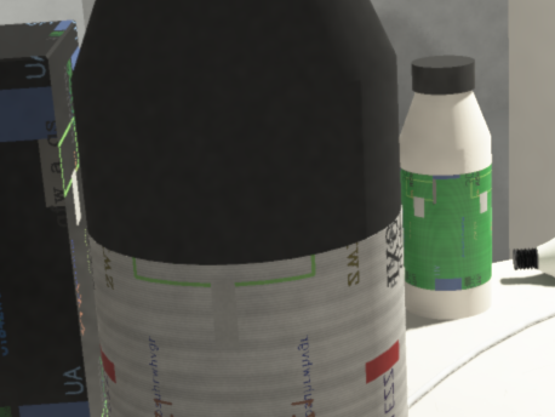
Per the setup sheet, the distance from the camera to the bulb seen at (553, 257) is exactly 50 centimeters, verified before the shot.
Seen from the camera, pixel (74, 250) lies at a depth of 29.6 centimeters.
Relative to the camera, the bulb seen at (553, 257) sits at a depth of 50 centimeters.
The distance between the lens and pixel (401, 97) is 296.9 centimeters.
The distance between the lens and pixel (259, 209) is 20.4 centimeters.
